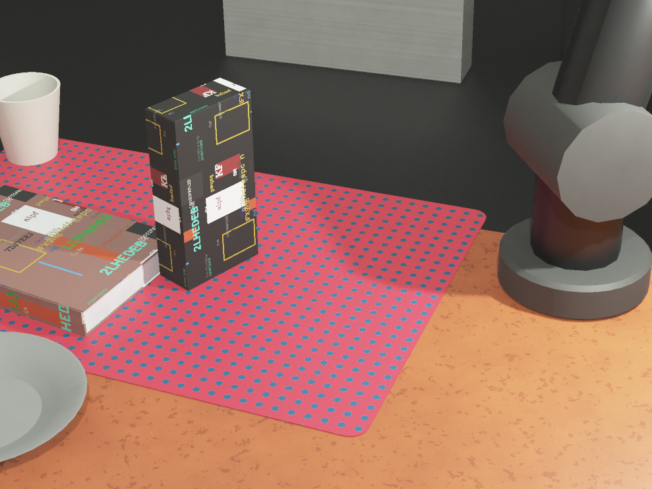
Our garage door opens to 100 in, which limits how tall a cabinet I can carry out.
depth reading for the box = 44.9 in
